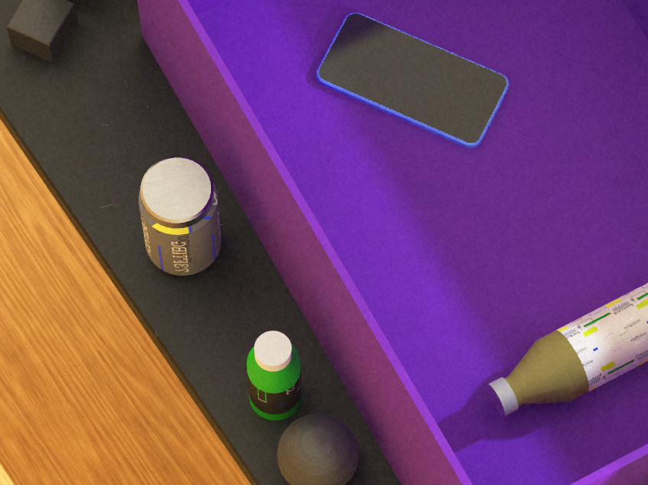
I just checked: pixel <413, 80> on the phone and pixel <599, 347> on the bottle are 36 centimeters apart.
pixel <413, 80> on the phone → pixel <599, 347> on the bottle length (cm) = 36
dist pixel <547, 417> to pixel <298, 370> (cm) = 26
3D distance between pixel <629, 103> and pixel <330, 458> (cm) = 51
